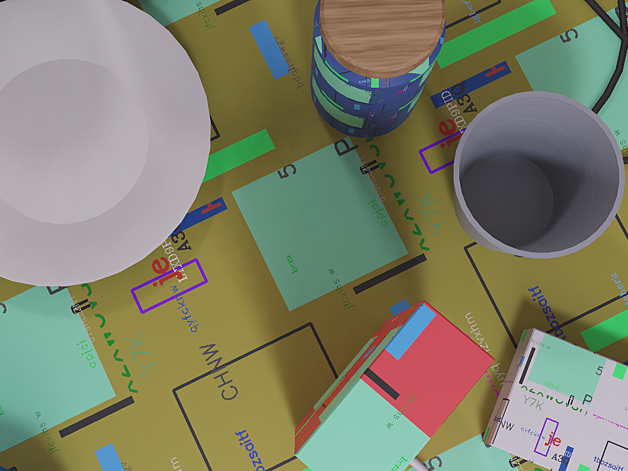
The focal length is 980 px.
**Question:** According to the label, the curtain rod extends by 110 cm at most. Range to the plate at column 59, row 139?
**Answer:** It's about 59.6 cm away.

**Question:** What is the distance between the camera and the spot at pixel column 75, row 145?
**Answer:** About 59.5 cm.

